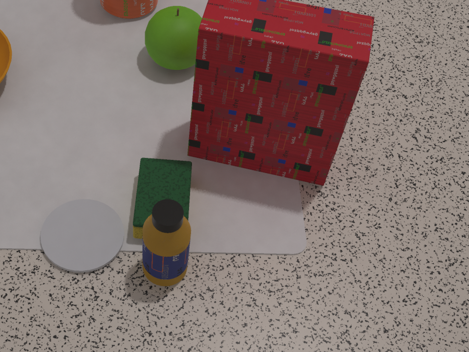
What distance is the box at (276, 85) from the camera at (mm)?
702 mm.
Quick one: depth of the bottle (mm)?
668 mm.
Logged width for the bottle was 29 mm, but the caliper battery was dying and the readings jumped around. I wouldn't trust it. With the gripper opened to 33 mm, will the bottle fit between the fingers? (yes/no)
No.
